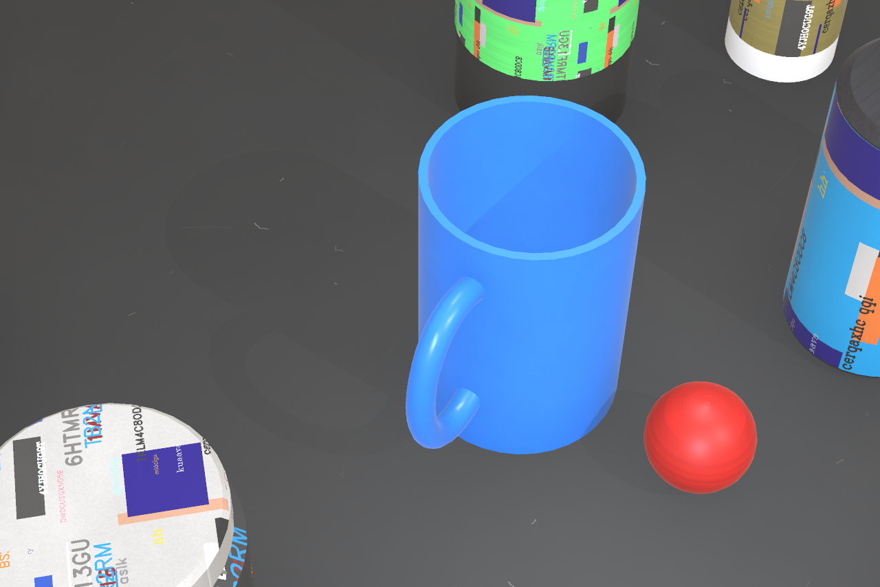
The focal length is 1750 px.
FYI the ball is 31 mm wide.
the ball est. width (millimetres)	31
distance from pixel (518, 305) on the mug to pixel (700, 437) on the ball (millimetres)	66
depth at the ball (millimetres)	476
